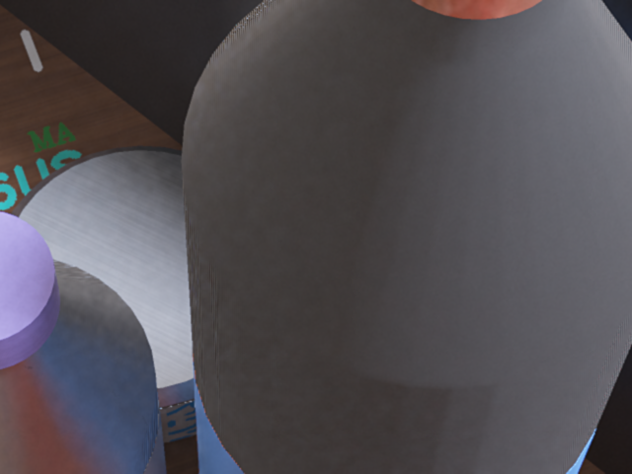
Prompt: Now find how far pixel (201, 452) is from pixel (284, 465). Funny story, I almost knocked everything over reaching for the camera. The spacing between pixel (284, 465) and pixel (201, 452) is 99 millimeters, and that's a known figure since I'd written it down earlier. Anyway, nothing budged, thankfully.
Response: 99 millimeters.

